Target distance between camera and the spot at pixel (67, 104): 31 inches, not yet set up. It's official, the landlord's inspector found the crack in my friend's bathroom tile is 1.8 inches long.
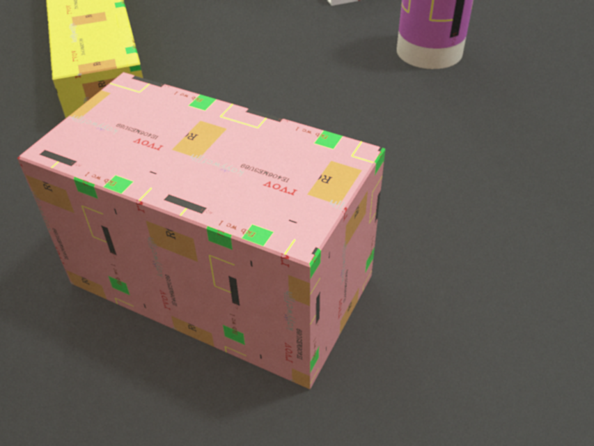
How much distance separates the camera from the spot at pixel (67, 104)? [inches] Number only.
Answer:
14.5
